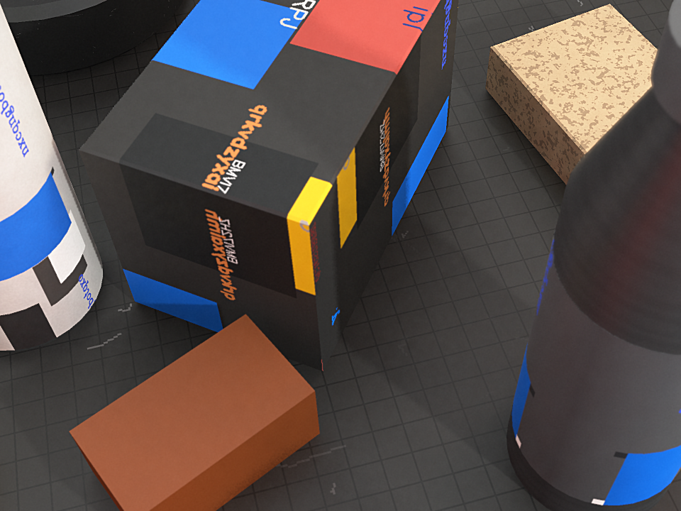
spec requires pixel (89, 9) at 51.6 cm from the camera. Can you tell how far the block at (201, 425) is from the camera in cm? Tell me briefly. It's roughly 26.1 centimetres from the lens.
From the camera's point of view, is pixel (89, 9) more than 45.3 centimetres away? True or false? False.
